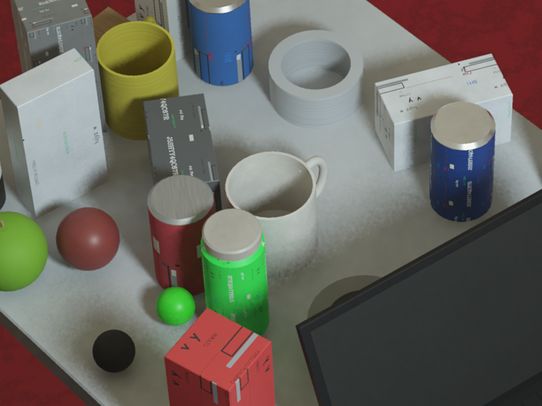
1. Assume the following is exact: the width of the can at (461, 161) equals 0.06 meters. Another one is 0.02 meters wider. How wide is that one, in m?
0.08 meters
